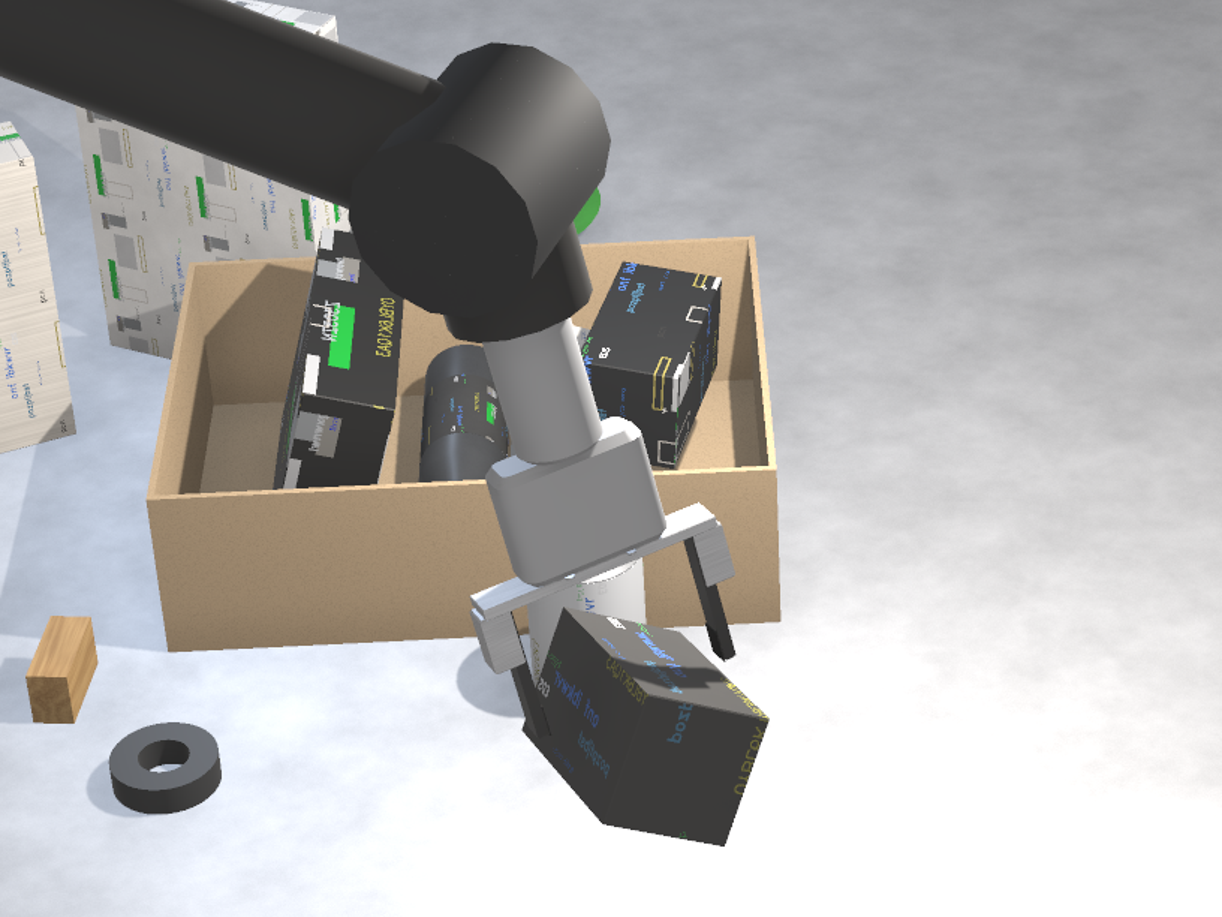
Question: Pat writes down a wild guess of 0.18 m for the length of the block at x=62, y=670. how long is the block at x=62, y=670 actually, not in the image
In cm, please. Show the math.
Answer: Distance: about 220.8 cm
Endpoints: (41, 722), (81, 617)
Span in pixels = sqrt((81 - 41)^2 + (722 - 617)^2) = 112 px
Focal length: about 3470 px
Actual span = distance * span in pixels / focal length = 220.8 * 112 / 3470 = 7.1 cm
